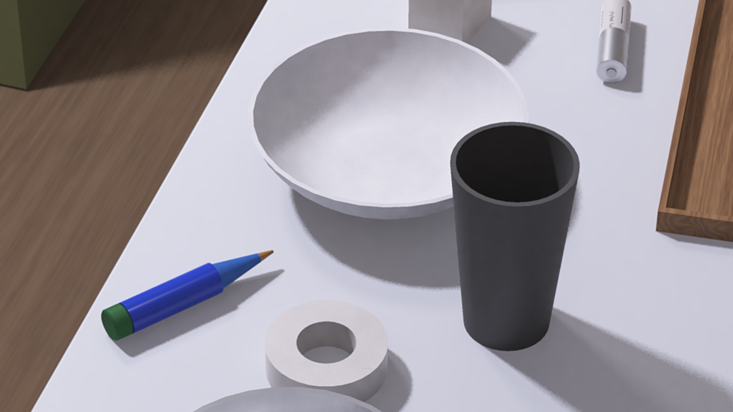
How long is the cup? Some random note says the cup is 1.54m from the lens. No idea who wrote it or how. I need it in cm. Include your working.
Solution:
Depth ≈ 141.0 cm
Edge pixels: (479, 343), (523, 122)
Span in pixels = √((523 − 479)² + (343 − 122)²) = 225 px
Focal length ≈ 2640 px
True span = depth × span in pixels ÷ focal length = 141.0 × 225 ÷ 2640 = 12.0 cm
